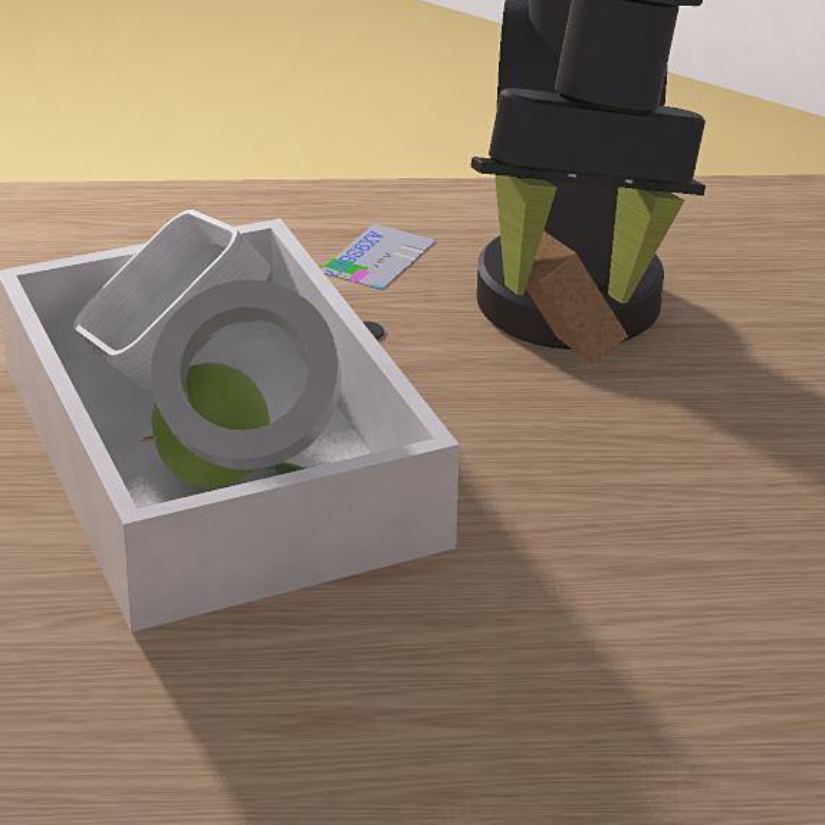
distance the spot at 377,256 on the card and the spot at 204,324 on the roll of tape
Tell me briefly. The distance is about 33 cm.
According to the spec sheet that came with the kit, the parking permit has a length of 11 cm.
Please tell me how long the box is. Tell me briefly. Around 7 cm, longest side.
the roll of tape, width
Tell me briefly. That'd be about 11 cm.
